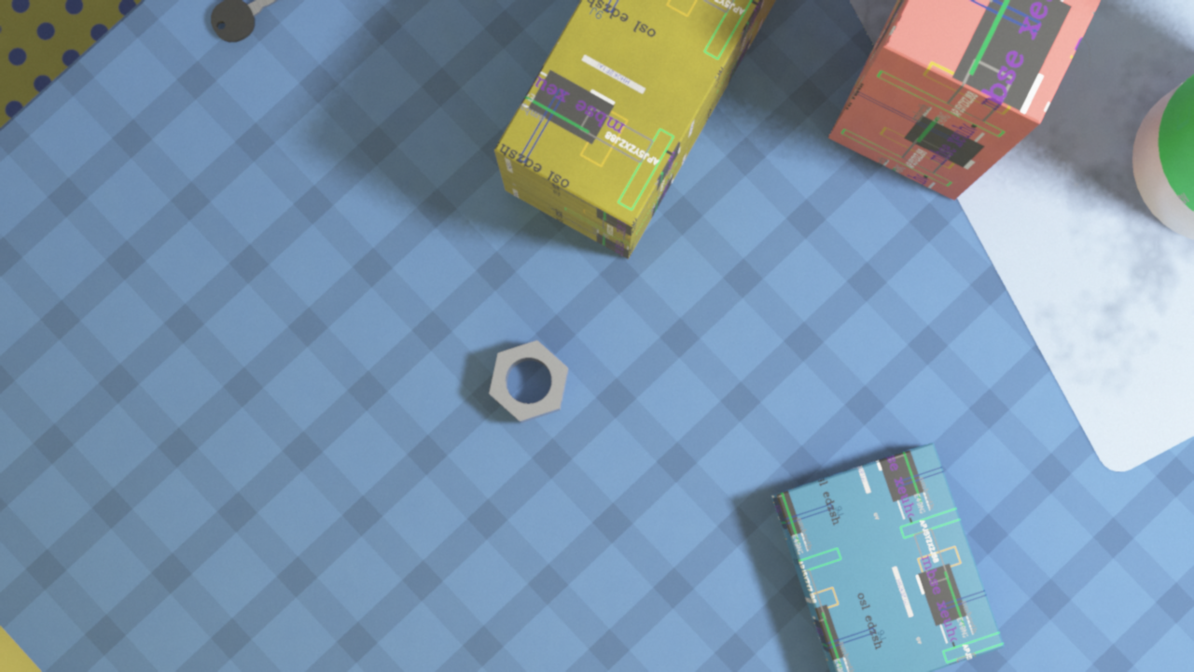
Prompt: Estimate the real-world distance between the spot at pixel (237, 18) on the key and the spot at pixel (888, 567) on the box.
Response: 38.7 centimetres

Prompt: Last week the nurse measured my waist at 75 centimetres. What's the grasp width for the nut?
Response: 3.2 centimetres

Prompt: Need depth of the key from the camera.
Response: 87.2 centimetres

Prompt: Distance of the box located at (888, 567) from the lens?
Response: 82.3 centimetres

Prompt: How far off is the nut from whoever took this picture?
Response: 84.3 centimetres

